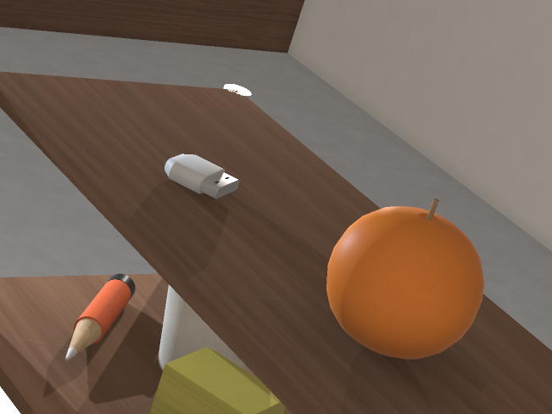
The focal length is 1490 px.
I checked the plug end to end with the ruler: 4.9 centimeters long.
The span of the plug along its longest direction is 4.9 centimeters.
